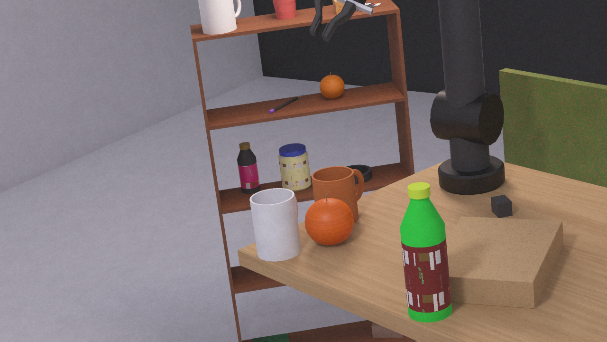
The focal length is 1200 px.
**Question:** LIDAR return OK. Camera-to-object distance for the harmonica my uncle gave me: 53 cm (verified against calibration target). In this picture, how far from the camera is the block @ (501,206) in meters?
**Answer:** roughly 1.95 metres

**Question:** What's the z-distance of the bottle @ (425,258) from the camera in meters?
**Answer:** roughly 1.62 metres

